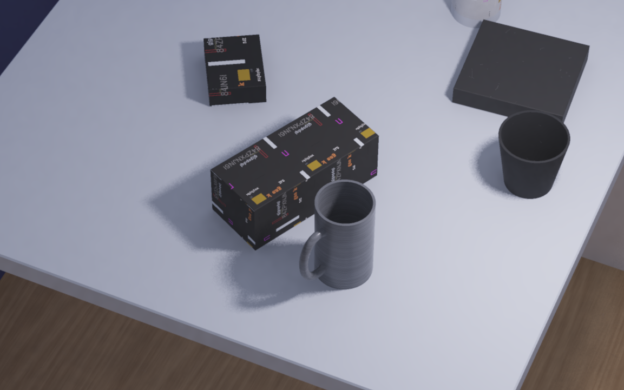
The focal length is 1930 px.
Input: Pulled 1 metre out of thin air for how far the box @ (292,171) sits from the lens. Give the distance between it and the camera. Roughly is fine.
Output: 2.2 metres from the camera.
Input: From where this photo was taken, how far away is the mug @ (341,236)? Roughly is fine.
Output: Depth: 2.1 metres.
